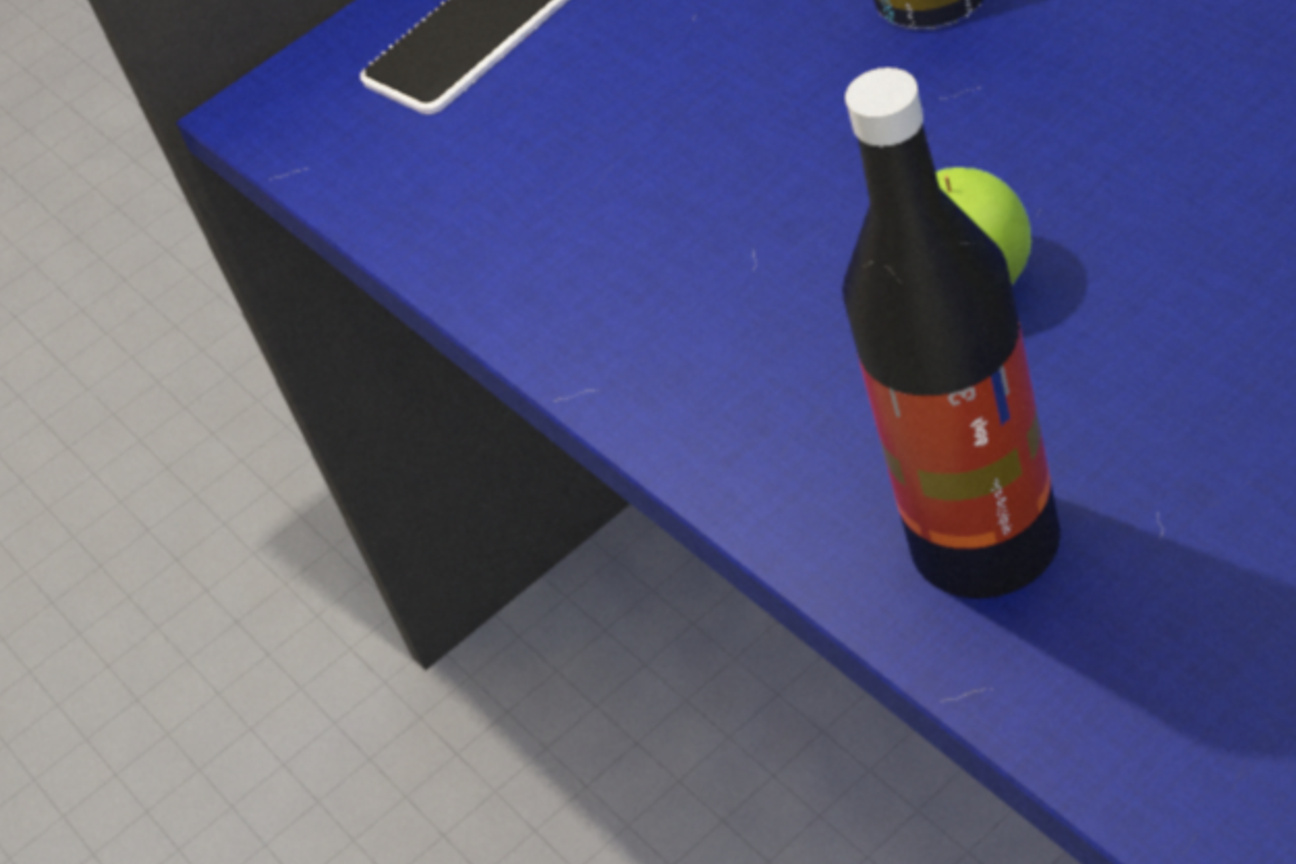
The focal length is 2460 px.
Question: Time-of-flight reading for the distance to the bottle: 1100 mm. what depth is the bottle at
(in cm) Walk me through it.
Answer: Depth = 110.0 cm (as stated)
No estimate is needed, so the answer is 110.0 cm.
